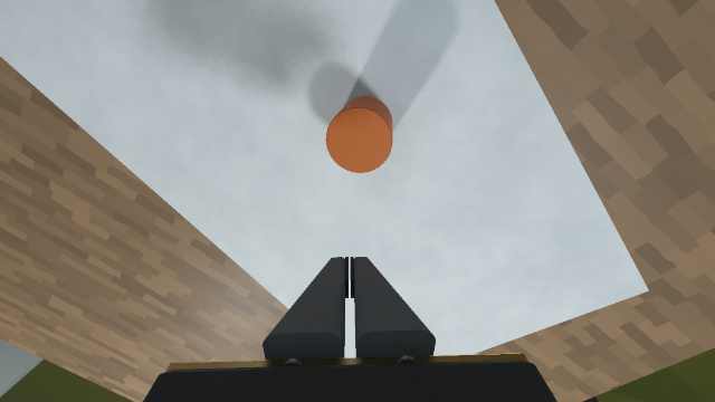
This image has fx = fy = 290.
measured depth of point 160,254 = 14.6 inches
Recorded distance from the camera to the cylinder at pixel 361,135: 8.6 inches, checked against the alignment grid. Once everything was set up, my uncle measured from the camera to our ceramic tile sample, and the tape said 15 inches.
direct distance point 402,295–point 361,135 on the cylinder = 9.1 inches
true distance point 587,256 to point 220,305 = 18.2 inches
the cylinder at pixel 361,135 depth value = 8.6 inches
